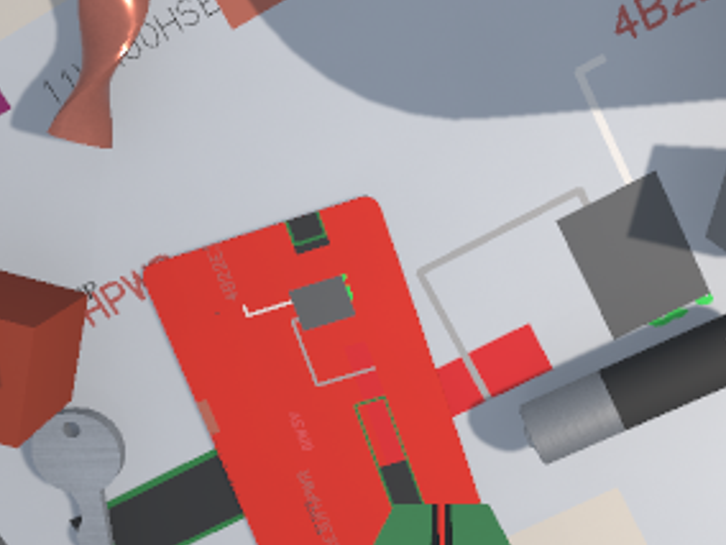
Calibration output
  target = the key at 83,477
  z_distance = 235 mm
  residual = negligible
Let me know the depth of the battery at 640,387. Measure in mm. around 202 mm
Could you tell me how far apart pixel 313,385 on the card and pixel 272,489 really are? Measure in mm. around 32 mm
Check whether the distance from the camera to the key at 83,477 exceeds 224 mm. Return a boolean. true
